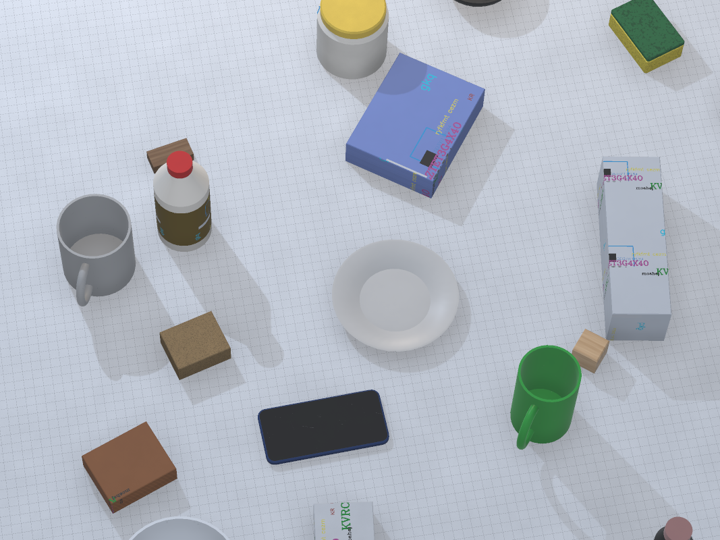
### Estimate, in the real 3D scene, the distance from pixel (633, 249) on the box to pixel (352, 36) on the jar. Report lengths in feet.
1.4 ft

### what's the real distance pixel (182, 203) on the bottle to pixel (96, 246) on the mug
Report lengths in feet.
0.5 ft

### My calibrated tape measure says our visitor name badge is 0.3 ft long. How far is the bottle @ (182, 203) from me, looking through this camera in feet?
9.4 ft

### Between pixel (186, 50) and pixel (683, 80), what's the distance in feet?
2.1 ft

